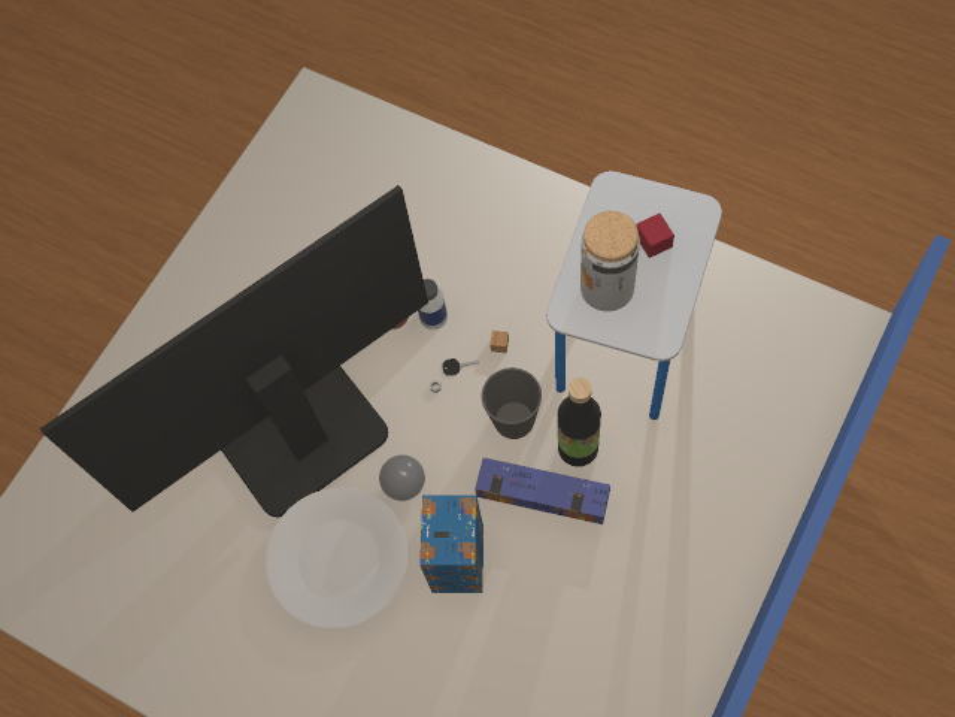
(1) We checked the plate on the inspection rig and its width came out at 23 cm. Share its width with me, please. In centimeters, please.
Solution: Measured across, the plate comes to 23 cm.
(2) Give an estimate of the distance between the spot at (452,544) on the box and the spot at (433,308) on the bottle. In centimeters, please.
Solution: Measured point to point, the spot at (452,544) on the box and the spot at (433,308) on the bottle are 45 cm apart.
